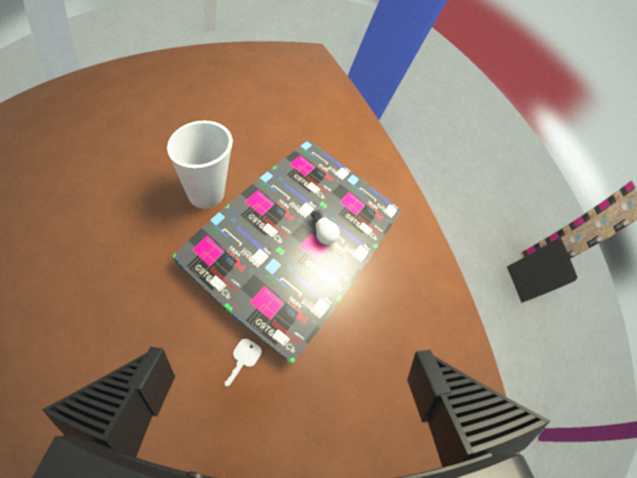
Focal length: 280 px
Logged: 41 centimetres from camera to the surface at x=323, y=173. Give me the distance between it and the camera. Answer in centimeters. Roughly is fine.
41 centimetres
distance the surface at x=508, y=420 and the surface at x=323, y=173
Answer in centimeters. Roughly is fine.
roughly 38 centimetres
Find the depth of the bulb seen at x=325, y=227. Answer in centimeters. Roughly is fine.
roughly 34 centimetres
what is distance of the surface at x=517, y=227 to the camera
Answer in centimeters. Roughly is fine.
roughly 211 centimetres
